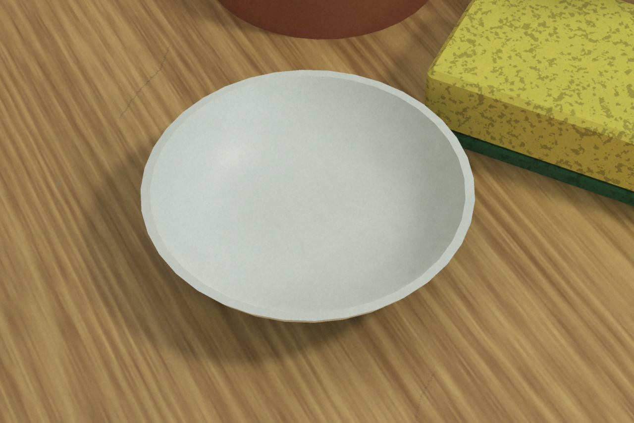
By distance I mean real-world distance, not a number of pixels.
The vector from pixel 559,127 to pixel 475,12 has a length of 6 centimetres.
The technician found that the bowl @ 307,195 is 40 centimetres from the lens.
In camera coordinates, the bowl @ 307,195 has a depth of 40 centimetres.
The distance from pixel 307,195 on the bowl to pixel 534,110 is 8 centimetres.
